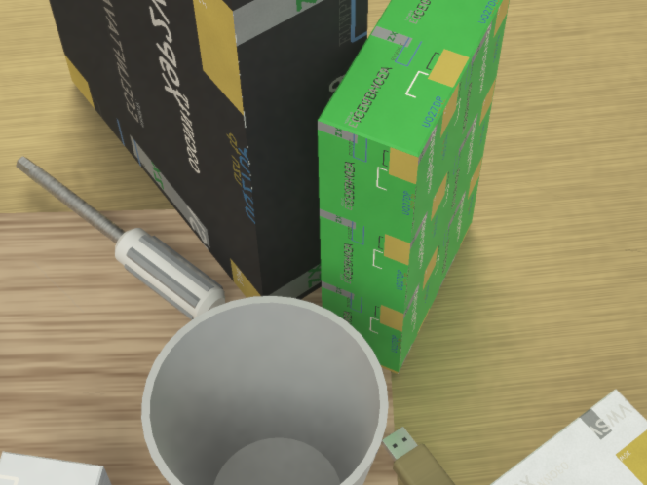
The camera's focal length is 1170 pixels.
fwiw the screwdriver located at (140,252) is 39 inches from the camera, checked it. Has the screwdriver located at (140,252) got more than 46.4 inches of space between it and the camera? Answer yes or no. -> no
